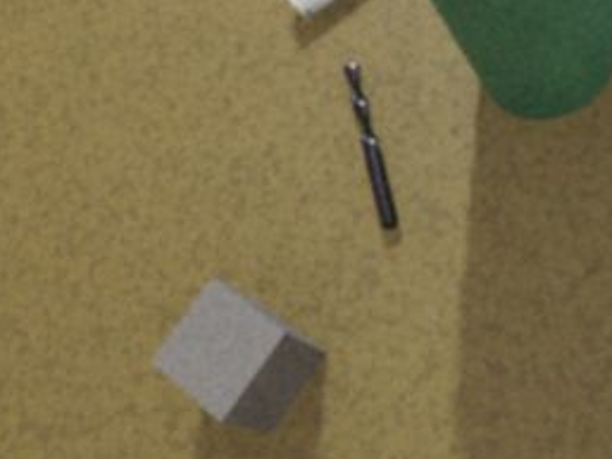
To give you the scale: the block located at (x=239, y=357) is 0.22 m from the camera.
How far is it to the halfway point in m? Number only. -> 0.11
